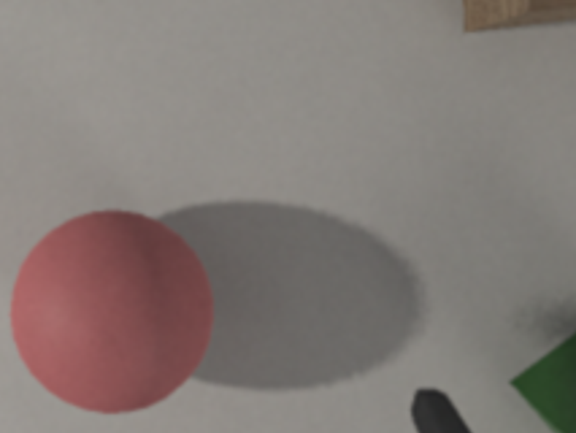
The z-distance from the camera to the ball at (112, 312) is 15.4 cm.
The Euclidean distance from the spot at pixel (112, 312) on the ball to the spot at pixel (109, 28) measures 8.2 cm.
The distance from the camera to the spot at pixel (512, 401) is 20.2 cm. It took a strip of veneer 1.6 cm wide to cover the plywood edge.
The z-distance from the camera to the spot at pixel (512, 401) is 20.2 cm.
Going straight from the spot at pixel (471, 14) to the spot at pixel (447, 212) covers 4.7 cm.
